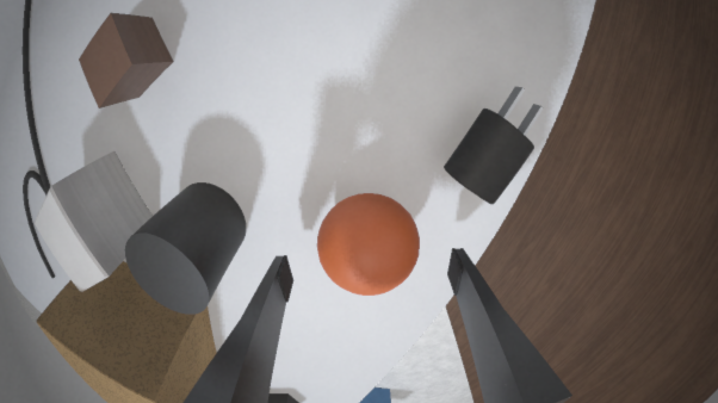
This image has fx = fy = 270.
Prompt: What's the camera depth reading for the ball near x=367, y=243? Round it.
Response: The depth is 9 centimeters.

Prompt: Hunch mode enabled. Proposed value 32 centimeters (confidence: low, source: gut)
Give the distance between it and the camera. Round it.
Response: About 9 centimeters.

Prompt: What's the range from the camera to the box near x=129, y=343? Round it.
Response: I'd say 10 centimeters.

